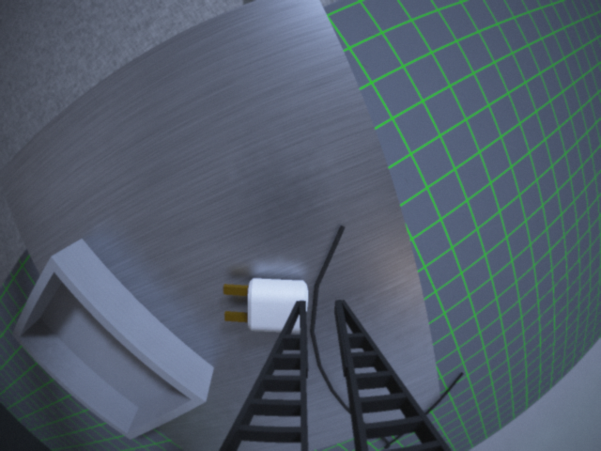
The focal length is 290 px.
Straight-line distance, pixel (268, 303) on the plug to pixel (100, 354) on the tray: 7.3 inches.
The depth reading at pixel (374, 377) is 3.3 inches.
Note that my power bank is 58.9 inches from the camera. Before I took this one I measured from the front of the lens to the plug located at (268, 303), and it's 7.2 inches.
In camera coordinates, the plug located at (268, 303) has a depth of 7.2 inches.
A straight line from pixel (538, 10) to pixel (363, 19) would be 7.9 inches long.
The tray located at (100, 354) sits 8.3 inches from the camera.
